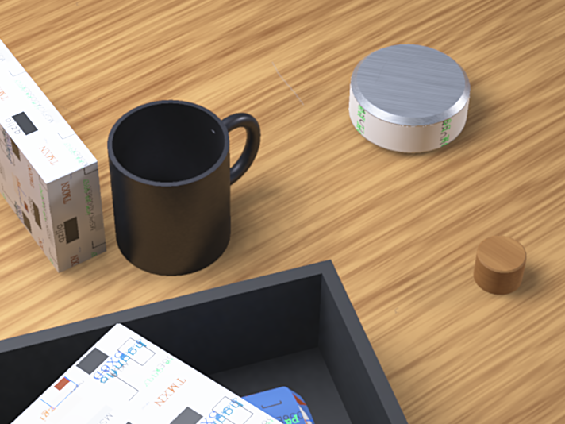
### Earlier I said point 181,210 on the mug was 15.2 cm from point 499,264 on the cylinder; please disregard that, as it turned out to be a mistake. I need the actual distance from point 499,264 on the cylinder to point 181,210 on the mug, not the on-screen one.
20.8 cm.

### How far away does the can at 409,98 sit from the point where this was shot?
108.8 cm.

